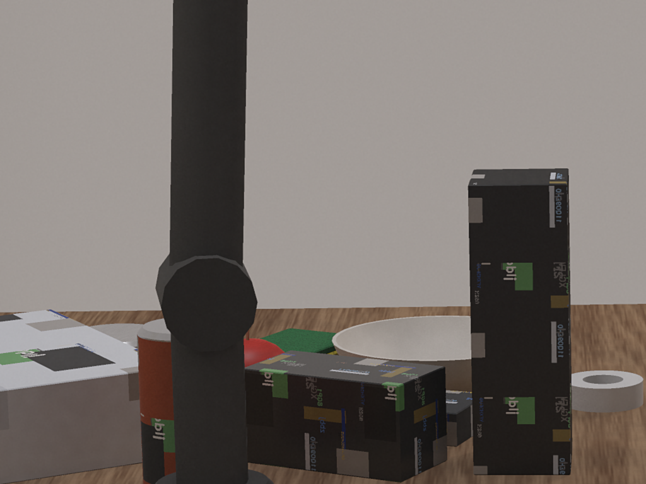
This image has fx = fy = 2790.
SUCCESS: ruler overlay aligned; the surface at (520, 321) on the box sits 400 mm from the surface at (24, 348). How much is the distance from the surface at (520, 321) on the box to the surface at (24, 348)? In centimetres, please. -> 40 centimeters.
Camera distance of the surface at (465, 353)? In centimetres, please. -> 231 centimeters.
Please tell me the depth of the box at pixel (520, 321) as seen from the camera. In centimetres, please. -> 196 centimeters.
